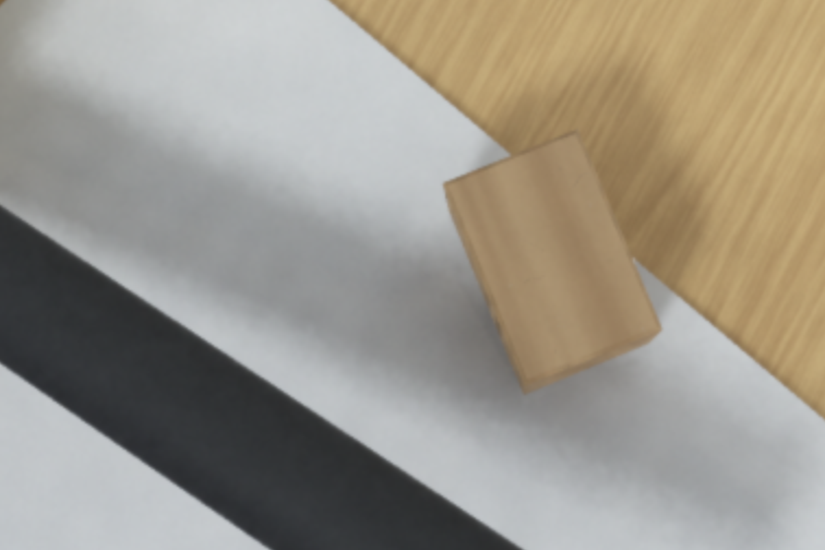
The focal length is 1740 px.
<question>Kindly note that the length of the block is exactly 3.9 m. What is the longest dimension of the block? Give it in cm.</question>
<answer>That 3.9 m doesn't fit this picture. I'd estimate 3.9 centimetres.</answer>
